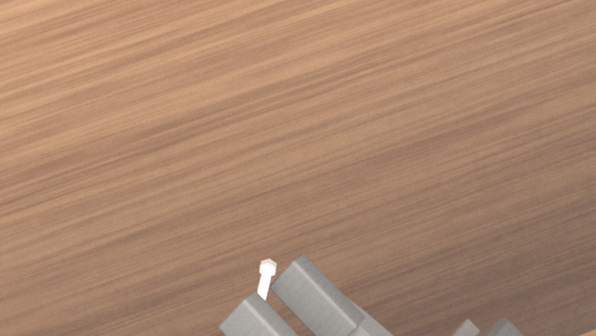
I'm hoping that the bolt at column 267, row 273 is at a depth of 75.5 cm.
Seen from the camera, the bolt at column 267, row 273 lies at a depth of 39.1 cm.
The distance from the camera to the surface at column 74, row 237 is 55.2 cm.
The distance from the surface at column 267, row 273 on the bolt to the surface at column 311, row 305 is 1.7 cm.
